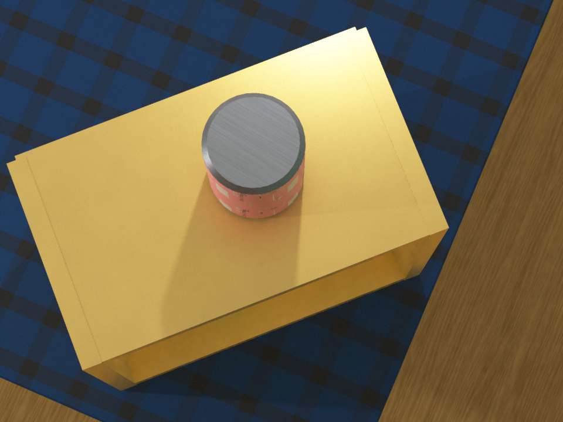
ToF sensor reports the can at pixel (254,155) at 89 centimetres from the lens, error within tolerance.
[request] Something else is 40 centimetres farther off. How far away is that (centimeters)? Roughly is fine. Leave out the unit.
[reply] 129
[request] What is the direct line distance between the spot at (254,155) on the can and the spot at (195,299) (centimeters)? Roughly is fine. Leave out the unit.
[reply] 12
